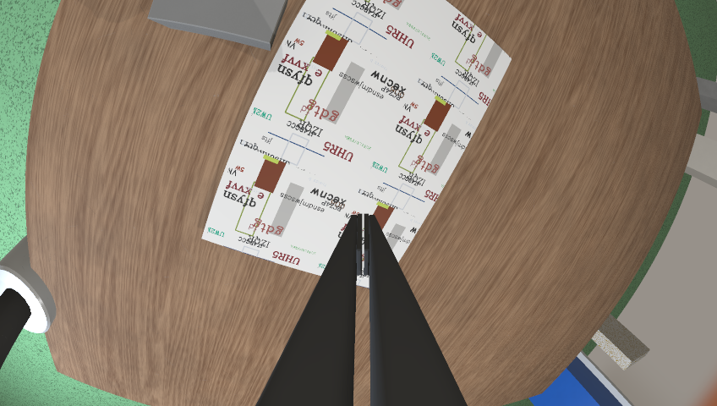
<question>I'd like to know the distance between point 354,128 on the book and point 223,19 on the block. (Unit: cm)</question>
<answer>11.3cm.</answer>
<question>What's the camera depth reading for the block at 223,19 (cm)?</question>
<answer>12.6cm.</answer>
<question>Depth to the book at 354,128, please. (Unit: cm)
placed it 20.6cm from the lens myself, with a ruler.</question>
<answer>20.6cm.</answer>
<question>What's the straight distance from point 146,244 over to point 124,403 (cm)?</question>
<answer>189cm.</answer>
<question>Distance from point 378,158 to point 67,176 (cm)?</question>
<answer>25.1cm.</answer>
